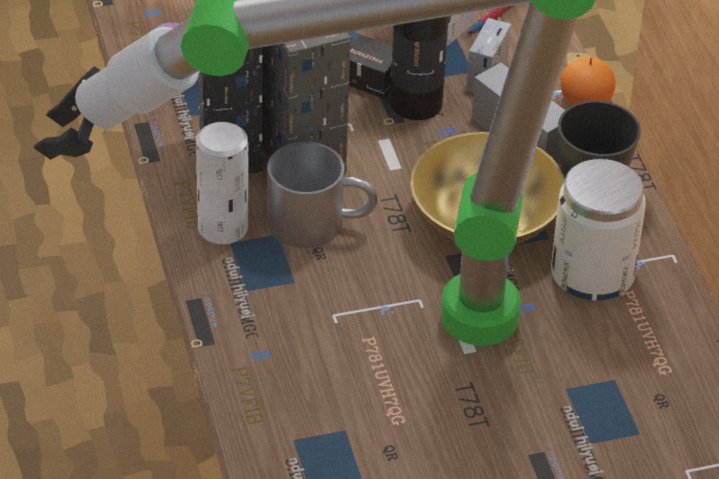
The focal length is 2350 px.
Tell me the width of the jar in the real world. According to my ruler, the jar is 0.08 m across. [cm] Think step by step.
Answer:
Physical size = 8.0 cm (as stated)
So the width is 8.0 cm.
